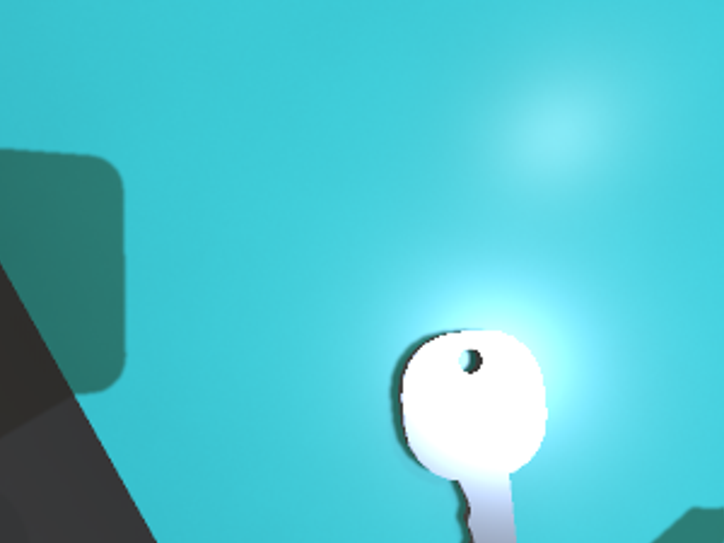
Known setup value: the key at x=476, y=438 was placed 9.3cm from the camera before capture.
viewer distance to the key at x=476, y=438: 9.3cm.
